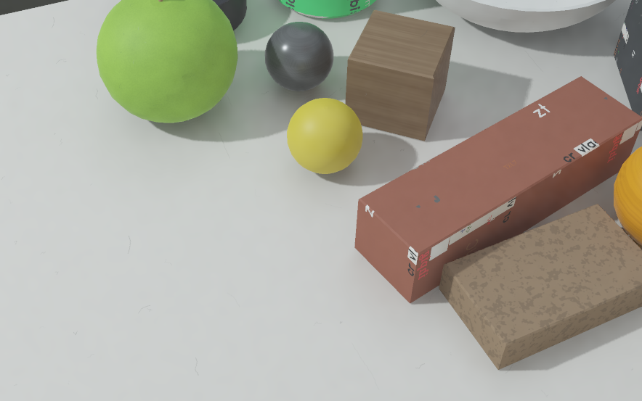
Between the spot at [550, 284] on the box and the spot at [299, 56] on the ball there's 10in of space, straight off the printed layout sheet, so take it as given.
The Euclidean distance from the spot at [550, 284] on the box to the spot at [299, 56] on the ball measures 10in.
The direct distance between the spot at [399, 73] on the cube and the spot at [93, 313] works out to 11in.
